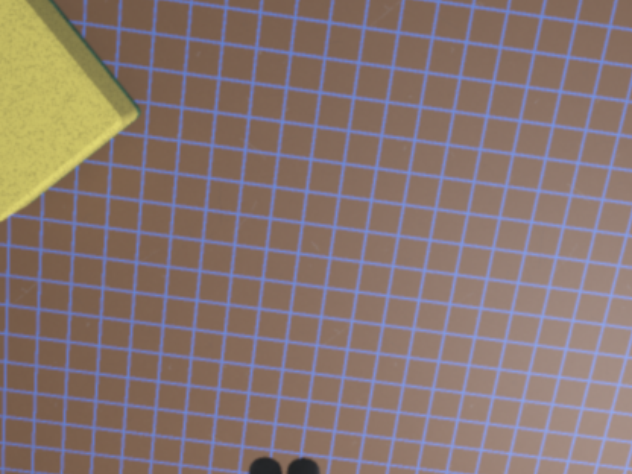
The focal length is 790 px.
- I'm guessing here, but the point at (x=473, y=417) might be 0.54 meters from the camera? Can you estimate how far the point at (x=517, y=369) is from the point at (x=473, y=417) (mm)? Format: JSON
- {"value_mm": 33}
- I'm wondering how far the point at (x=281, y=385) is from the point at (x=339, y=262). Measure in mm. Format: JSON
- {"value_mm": 70}
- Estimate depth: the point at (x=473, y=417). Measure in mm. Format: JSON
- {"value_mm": 392}
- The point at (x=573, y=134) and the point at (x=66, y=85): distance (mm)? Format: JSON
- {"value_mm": 219}
